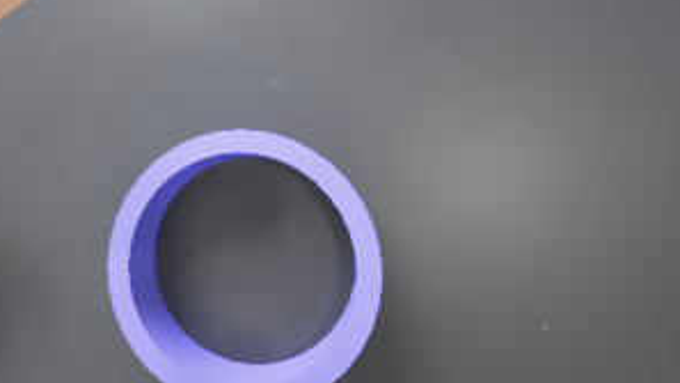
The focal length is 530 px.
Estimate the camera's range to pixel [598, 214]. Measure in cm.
19.4
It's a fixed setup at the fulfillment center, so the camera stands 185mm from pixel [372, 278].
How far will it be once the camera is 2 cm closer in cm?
16.5
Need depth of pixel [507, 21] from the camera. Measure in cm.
21
